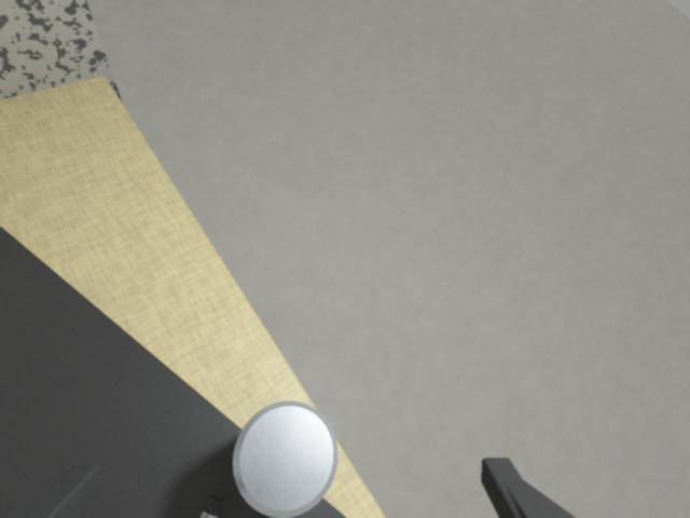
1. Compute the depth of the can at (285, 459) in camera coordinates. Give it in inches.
9.5
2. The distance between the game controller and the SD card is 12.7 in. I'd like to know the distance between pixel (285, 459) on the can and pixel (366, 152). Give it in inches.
63.2
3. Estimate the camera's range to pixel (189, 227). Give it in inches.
17.1
